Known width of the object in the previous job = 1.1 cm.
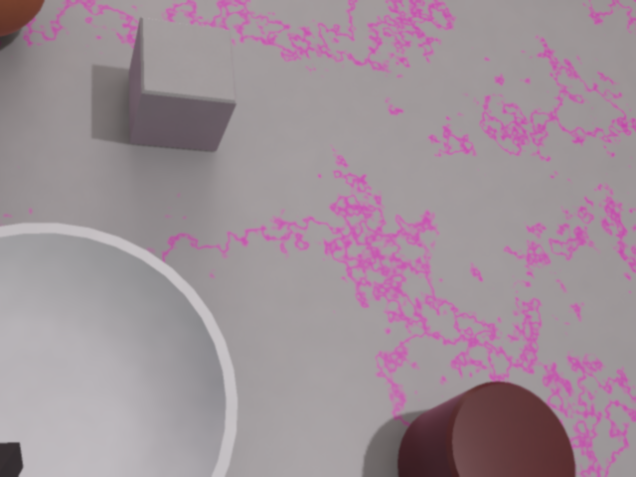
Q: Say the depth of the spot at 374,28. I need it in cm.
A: Around 30.7 cm.
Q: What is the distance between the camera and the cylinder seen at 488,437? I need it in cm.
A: Around 20.4 cm.
